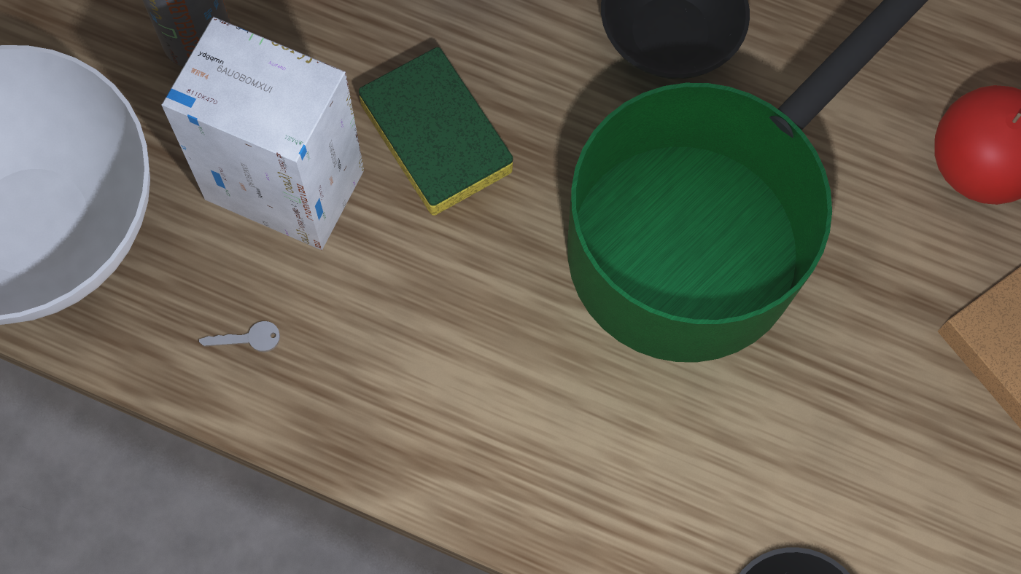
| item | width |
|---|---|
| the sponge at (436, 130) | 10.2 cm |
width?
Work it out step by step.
Physical size = 10.2 cm (as stated)
No estimate is needed, so the answer is 10.2 cm.
